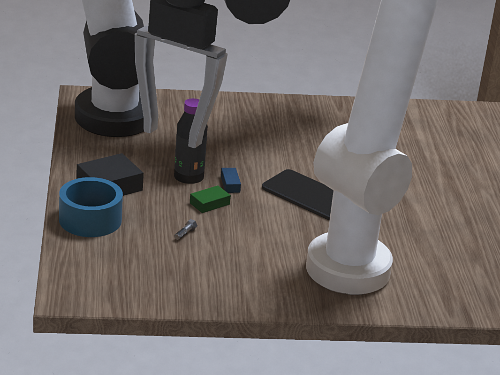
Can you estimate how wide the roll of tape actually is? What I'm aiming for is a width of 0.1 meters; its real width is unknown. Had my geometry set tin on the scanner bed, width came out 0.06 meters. About 0.09 meters.
